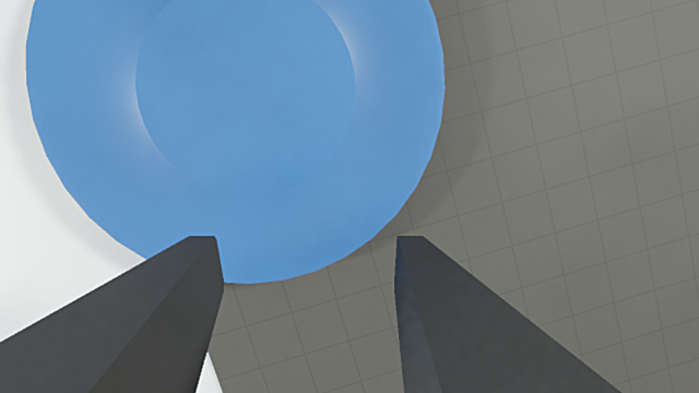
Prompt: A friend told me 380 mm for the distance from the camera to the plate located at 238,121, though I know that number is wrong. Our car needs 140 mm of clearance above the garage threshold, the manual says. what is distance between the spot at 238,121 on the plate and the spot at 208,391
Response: Just about 124 mm.

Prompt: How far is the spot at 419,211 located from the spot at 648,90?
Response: It's about 117 mm.

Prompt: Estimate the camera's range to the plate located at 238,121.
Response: Approximately 180 mm.

